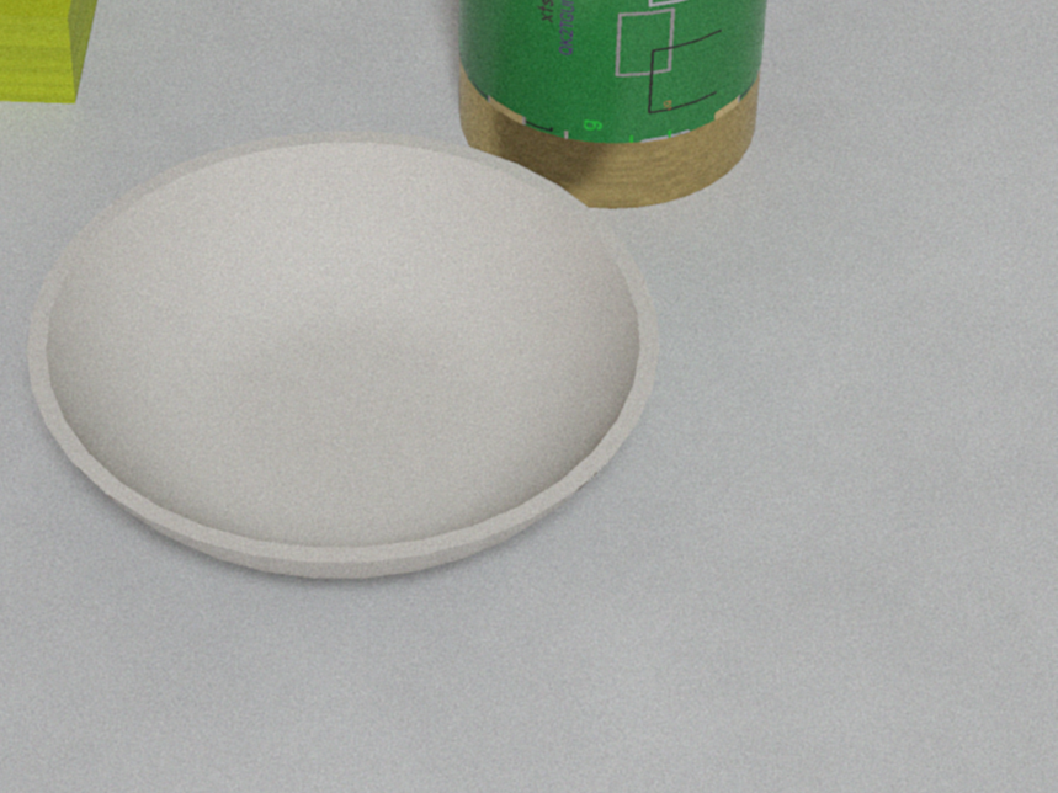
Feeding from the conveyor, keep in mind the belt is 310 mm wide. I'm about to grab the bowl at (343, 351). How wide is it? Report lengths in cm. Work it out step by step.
Distance from the camera ≈ 52.8 cm
Opposite edges: (27, 354), (658, 354)
Apparent span = 658 - 27 = 631 px
Focal length ≈ 3360 px
Real span = distance from the camera · apparent span / focal length = 52.8 · 631 / 3360 = 9.9 cm
